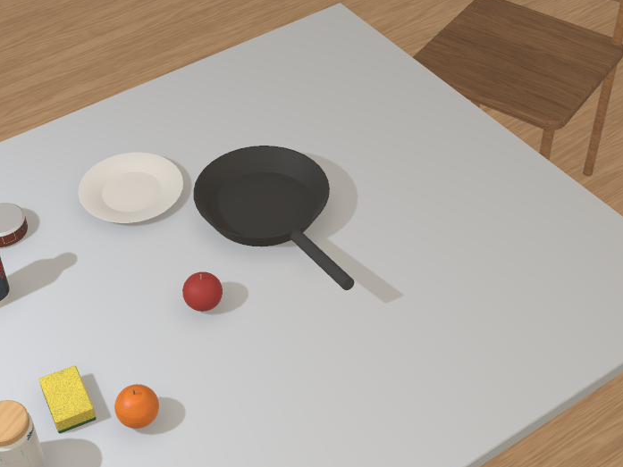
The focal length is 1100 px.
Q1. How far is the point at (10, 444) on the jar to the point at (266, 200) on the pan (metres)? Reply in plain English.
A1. From the point at (10, 444) on the jar to the point at (266, 200) on the pan it is 0.68m.

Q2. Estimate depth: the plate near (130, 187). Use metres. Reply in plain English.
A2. Along the camera's viewing axis, the plate near (130, 187) is 2m out.

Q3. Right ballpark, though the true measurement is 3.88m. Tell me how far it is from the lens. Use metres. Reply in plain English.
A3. The camera sees the plate near (130, 187) at a depth of 3.88m.

